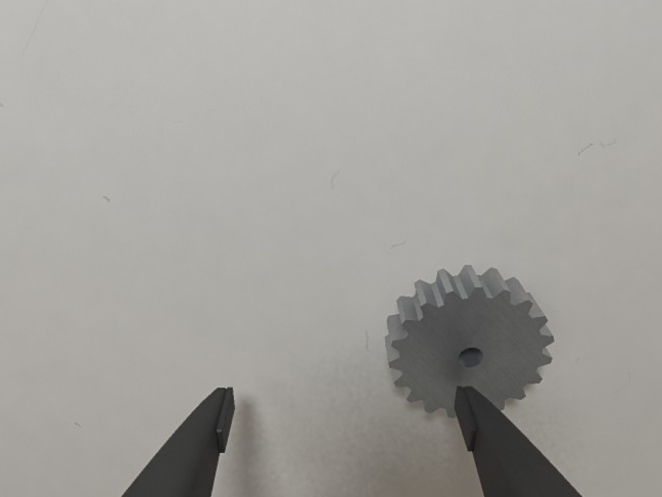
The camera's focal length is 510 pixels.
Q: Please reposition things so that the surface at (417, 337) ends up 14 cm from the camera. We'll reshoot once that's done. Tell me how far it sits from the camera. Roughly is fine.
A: about 16 cm
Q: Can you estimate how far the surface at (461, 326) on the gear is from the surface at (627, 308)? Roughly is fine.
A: about 6 cm
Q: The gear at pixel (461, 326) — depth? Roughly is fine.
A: about 16 cm
